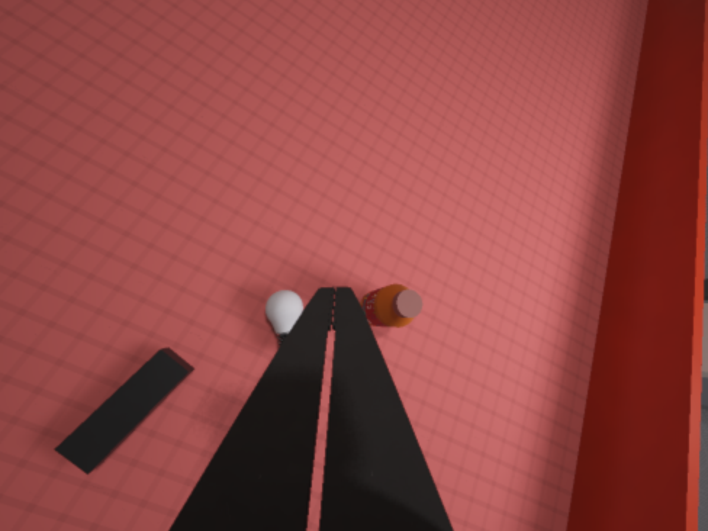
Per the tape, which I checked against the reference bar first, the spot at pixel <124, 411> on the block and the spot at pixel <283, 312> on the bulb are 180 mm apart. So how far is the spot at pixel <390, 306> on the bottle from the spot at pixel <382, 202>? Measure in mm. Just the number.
196
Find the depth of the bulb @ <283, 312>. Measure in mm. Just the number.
302
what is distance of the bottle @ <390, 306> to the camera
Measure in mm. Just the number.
285
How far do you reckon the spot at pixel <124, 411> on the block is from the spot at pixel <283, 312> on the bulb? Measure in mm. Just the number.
180
